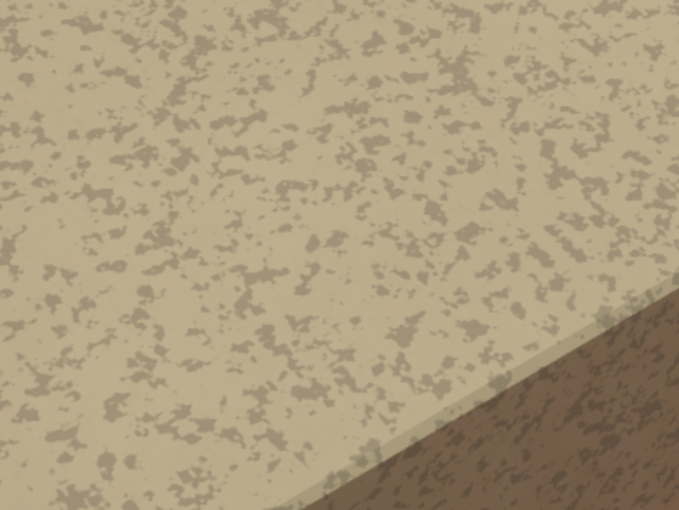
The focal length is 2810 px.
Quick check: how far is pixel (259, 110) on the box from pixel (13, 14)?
2.5 cm
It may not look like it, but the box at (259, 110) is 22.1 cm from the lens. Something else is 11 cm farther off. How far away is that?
33.1 cm
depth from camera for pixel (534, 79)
22.4 cm
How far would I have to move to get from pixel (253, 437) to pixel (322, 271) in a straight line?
1.6 cm
